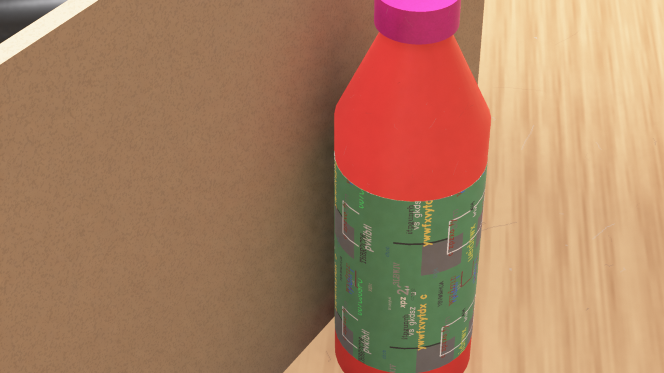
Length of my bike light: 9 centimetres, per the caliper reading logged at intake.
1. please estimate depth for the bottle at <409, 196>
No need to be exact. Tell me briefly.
Depth: 47 centimetres.
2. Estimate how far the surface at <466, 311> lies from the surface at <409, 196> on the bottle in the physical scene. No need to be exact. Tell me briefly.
roughly 8 centimetres
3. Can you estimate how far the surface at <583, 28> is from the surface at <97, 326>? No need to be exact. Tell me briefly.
About 43 centimetres.
